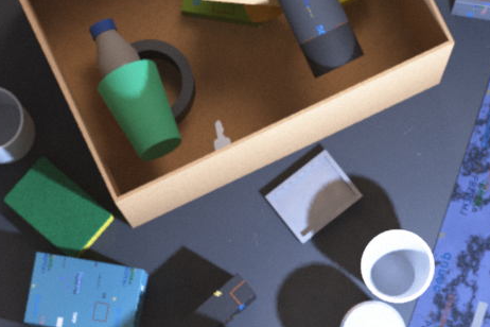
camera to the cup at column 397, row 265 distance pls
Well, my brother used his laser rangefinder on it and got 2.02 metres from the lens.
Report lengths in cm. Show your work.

Depth: about 202.0 cm, as given
Answer: 202.0 cm
